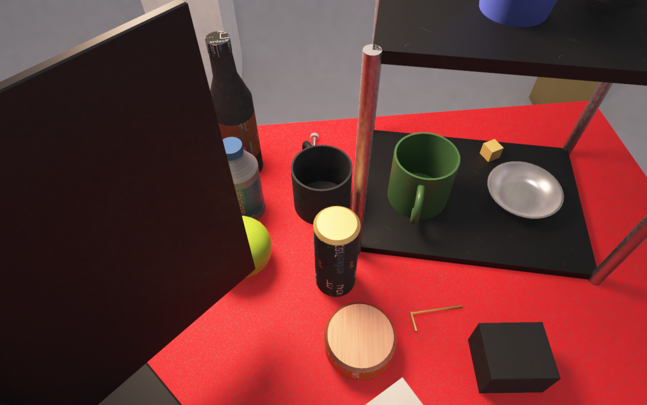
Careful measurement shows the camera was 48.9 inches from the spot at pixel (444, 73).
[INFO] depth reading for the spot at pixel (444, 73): 48.9 inches.
